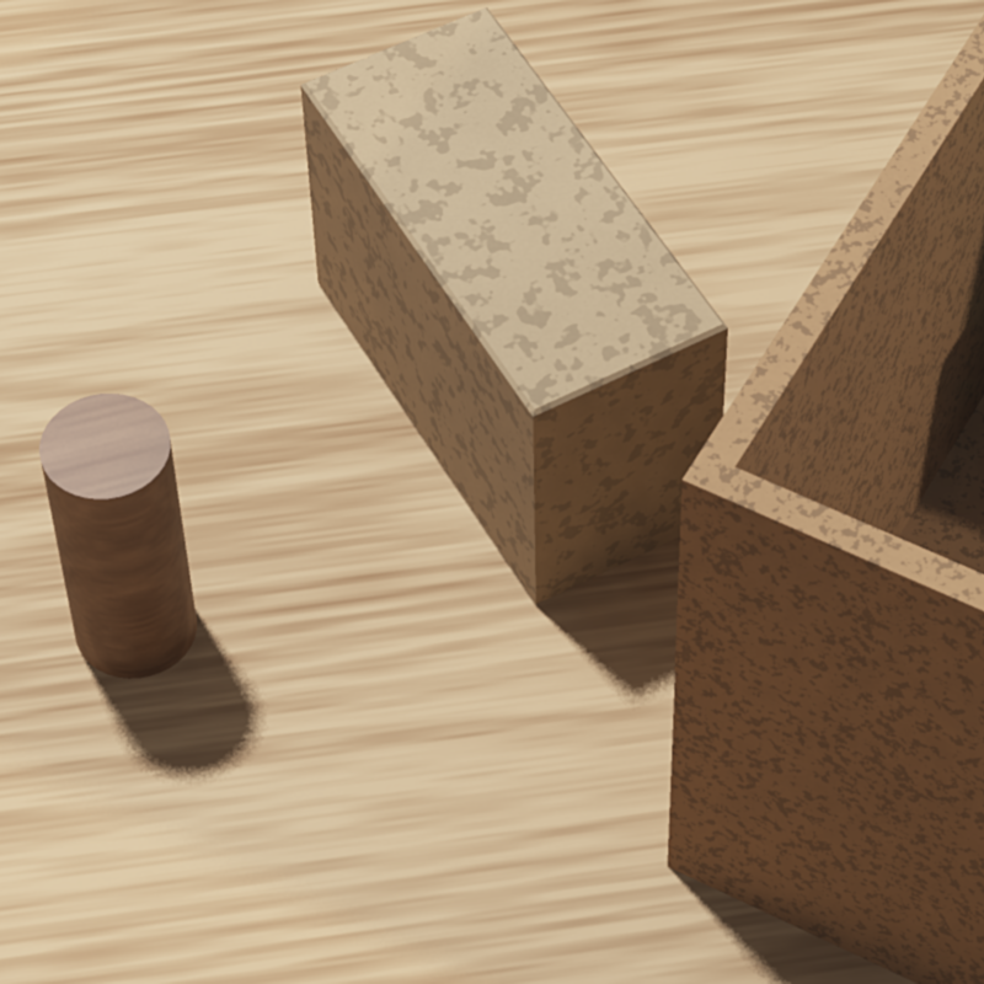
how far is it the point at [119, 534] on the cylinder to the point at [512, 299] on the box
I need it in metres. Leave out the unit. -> 0.083
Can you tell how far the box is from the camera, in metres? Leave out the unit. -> 0.687
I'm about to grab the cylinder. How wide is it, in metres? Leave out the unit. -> 0.022
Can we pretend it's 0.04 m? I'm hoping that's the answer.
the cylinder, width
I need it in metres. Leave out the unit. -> 0.022
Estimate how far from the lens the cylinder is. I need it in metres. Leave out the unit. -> 0.675
